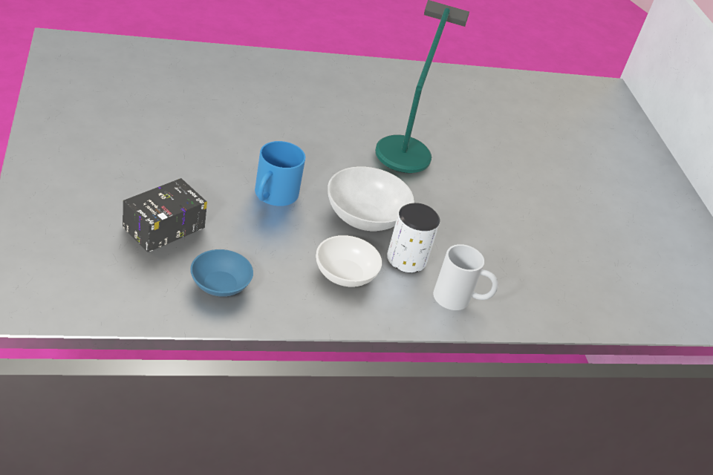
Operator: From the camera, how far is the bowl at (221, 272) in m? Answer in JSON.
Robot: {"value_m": 1.54}
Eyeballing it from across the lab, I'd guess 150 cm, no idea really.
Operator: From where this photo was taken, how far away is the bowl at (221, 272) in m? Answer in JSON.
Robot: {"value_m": 1.54}
